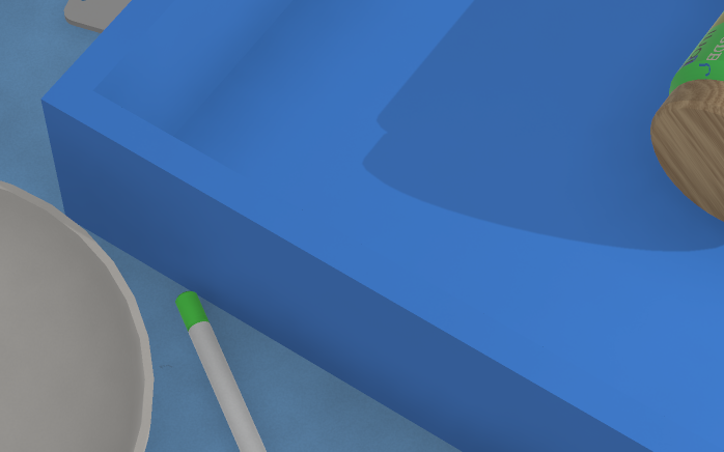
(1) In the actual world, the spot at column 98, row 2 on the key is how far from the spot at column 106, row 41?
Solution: 0.104 m.
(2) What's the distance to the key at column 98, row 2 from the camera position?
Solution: 1.008 m.
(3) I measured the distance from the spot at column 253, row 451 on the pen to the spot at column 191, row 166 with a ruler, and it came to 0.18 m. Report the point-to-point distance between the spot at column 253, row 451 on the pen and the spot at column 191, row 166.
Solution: 0.18 m.
